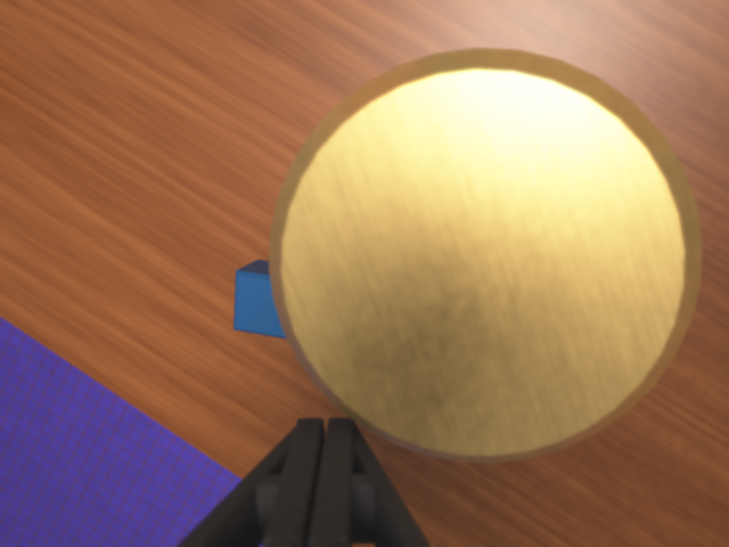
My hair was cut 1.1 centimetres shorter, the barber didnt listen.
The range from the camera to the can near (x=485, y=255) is 8.6 centimetres.
